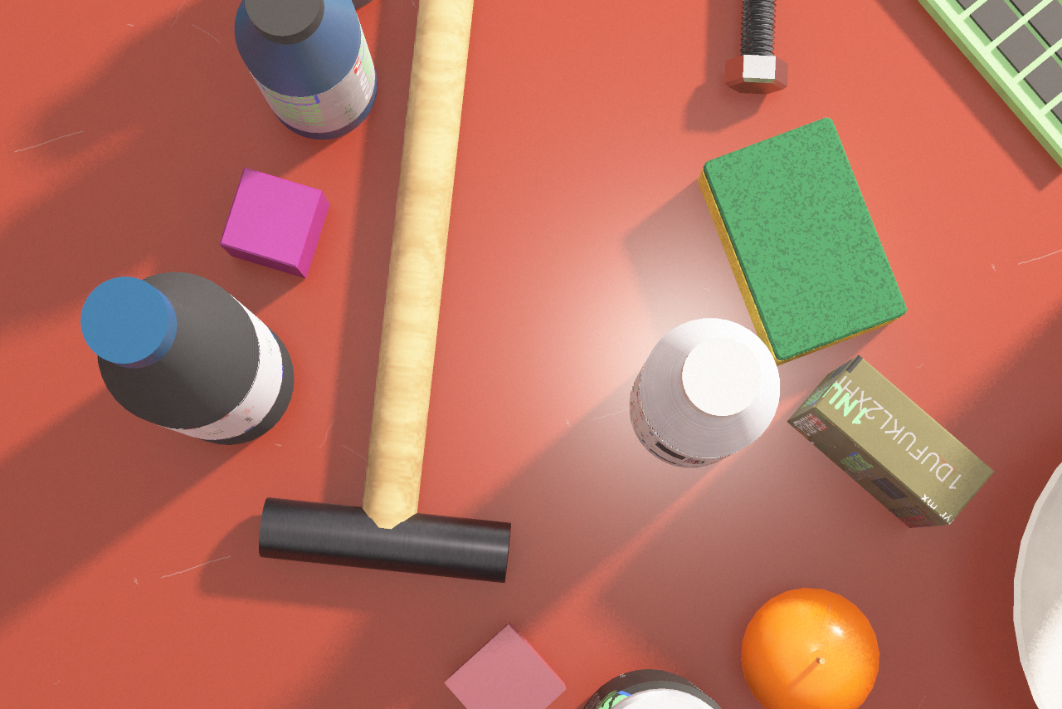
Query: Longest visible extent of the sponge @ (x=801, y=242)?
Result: 9.6 cm
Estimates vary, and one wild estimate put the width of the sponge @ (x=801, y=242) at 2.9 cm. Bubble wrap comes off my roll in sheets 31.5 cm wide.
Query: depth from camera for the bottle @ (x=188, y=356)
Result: 72.2 cm
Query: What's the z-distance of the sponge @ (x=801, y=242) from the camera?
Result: 87.5 cm
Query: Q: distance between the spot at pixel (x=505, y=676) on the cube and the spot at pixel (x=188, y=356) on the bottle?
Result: 22.3 cm
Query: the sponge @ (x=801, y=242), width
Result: 6.5 cm
